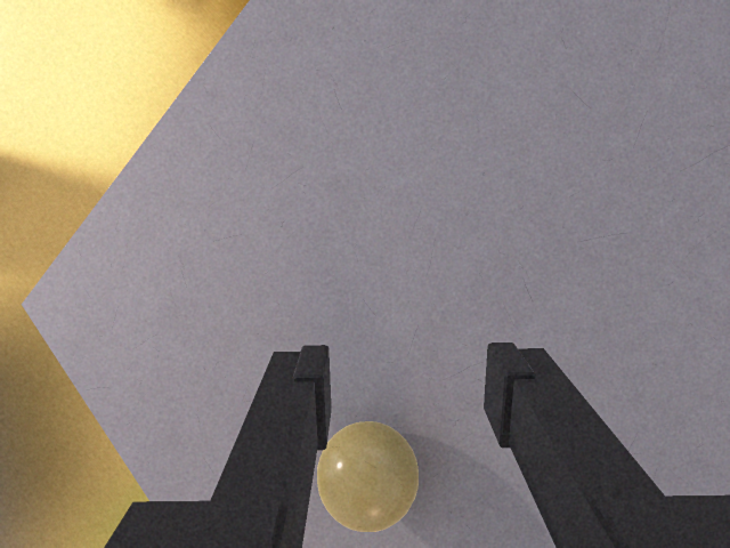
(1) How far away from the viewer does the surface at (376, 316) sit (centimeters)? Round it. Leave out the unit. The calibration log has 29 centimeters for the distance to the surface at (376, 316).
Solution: 29
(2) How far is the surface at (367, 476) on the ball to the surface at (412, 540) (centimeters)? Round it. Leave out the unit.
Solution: 8
